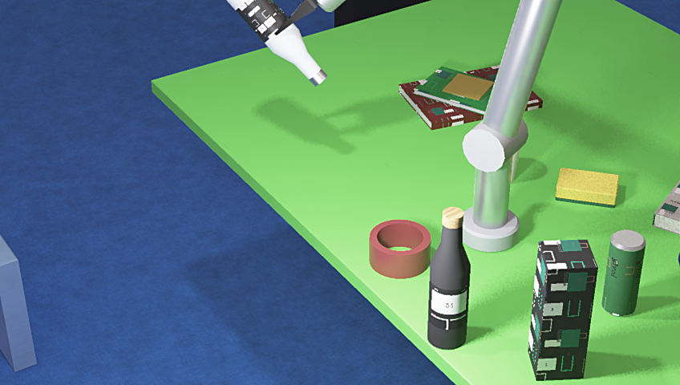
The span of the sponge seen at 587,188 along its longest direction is 0.1 m.
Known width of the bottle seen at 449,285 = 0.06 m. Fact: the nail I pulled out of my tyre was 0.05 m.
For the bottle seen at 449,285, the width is 0.06 m.
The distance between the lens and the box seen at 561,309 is 1.85 m.
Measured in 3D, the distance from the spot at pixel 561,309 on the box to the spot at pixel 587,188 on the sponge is 0.51 m.
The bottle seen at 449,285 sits 1.92 m from the camera.
